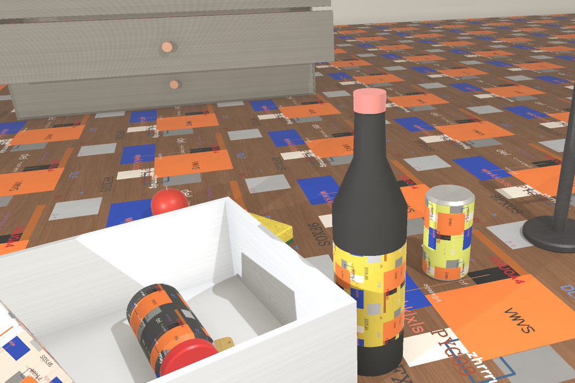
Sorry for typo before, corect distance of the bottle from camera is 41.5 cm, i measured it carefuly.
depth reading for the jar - 44.9 cm
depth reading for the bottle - 41.5 cm
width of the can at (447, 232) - 5.2 cm
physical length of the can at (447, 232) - 10.9 cm
